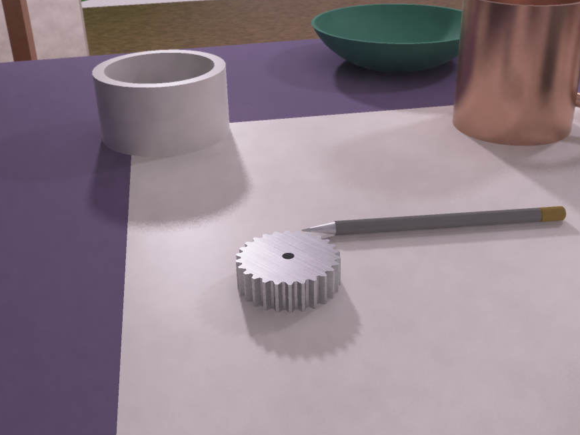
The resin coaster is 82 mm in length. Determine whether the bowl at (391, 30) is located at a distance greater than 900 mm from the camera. No.
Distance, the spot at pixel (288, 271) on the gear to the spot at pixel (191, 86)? Approx. 192 mm.
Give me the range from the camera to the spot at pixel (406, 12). Approx. 725 mm.
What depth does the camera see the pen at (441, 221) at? Approx. 384 mm.
